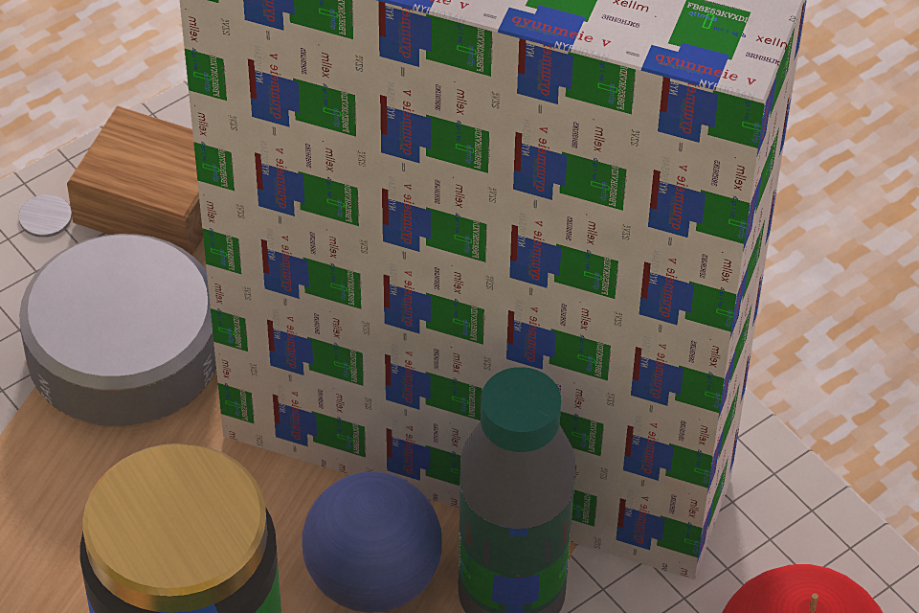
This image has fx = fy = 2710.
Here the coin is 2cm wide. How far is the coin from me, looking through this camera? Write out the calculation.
Actual size = 2.0 cm, as given
Edge pixels: (18, 215), (71, 215)
Apparent size = 71 - 18 = 53 px
Depth = focal length * actual size / apparent size = 2710 * 2.0 / 53 = 102.3 cm
